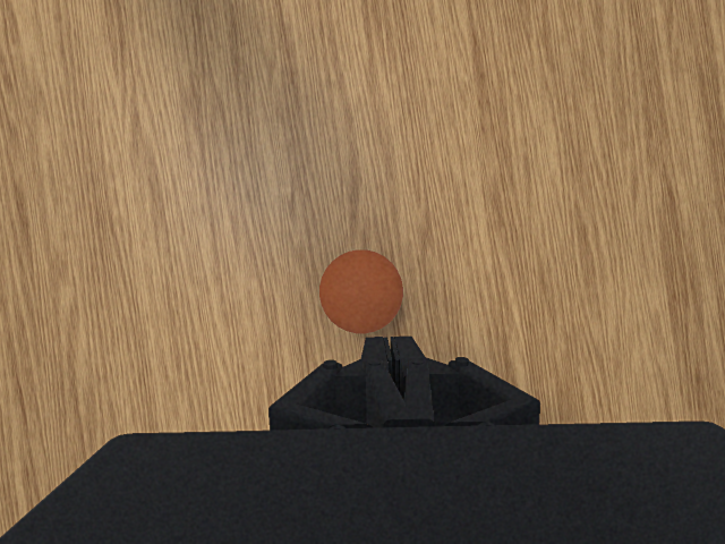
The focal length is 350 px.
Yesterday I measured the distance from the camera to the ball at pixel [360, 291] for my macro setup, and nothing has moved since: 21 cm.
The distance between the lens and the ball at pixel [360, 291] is 21 cm.
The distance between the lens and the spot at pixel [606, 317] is 27 cm.
